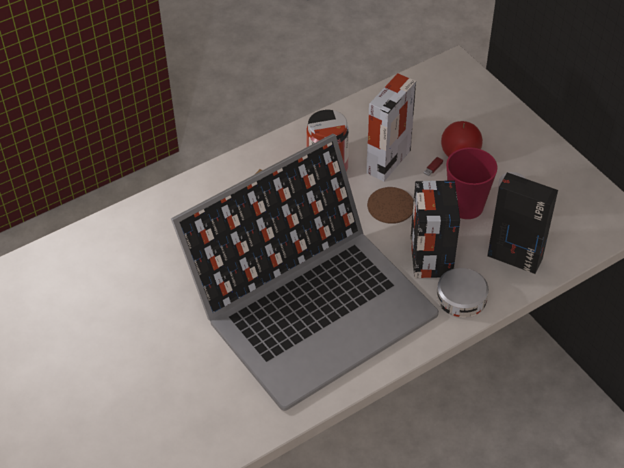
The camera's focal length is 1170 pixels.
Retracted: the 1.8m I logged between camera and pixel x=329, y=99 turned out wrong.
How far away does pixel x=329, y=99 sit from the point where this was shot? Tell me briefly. The depth at pixel x=329, y=99 is 3.33m.
